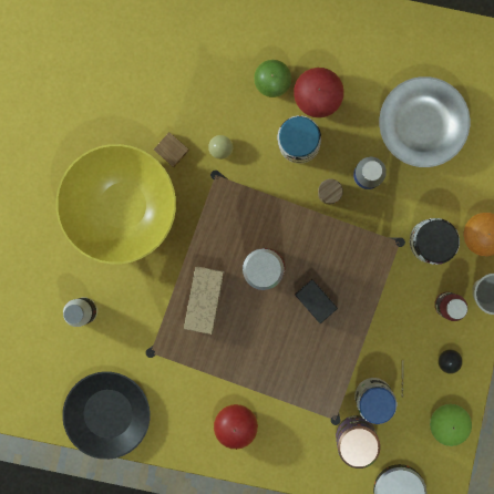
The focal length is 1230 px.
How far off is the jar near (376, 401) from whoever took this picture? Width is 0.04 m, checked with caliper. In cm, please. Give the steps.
Physical size = 4.0 cm, as given
Endpoints: (358, 406), (393, 395)
Apparent size = √((393 - 358)² + (406 - 395)²) = 37 px
Depth = focal length · physical size / apparent size = 1230 · 4.0 / 37 = 133.0 cm
